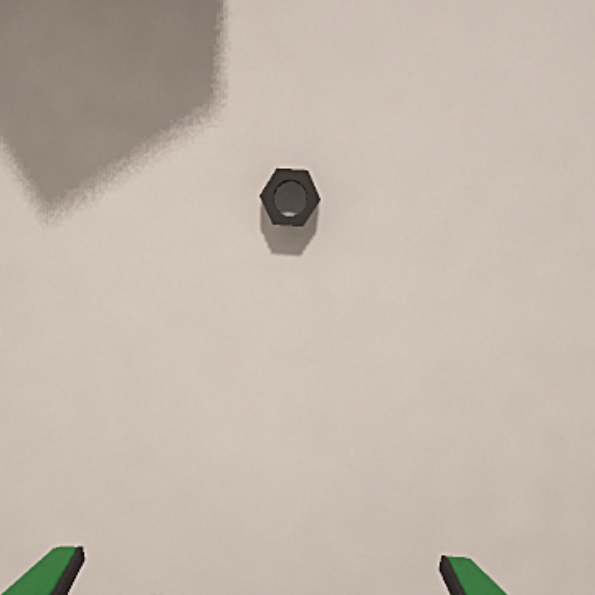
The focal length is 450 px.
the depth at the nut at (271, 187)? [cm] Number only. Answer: 14
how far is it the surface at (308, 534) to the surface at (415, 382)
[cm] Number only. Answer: 7.5
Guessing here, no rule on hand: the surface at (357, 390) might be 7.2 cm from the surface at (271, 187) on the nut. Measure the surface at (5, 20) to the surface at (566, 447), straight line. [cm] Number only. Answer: 22.9
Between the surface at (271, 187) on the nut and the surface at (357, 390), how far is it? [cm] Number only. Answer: 7.4
